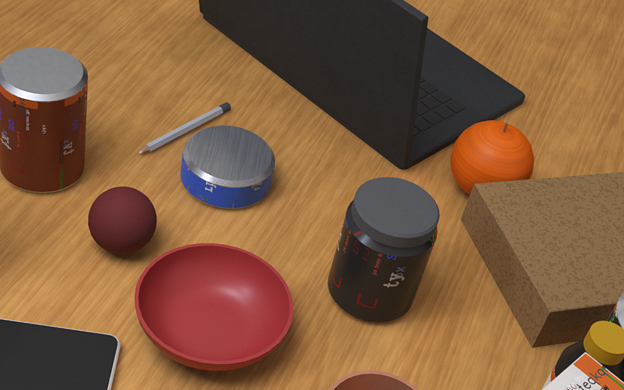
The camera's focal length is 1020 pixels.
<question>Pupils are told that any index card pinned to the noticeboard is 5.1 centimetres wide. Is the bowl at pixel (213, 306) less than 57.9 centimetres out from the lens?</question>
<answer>No.</answer>
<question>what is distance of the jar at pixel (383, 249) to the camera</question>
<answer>Roughly 80.2 centimetres.</answer>
